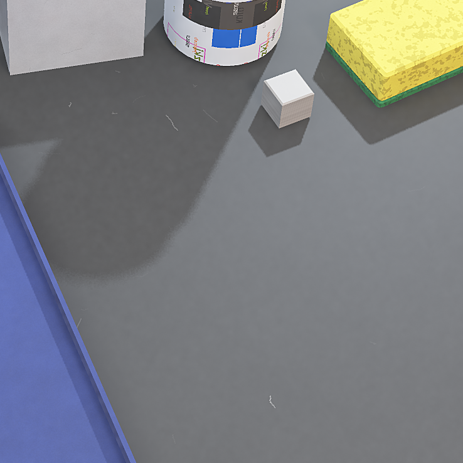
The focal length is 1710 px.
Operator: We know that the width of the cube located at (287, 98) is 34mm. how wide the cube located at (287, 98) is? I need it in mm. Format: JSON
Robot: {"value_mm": 34}
